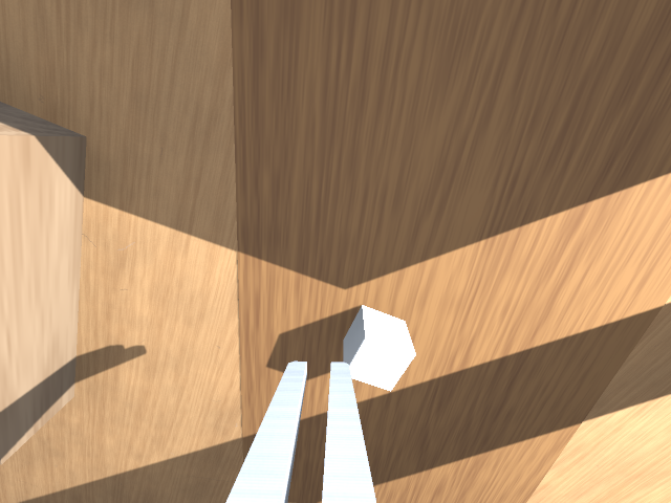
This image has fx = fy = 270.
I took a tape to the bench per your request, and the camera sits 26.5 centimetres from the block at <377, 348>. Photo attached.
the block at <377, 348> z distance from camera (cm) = 26.5
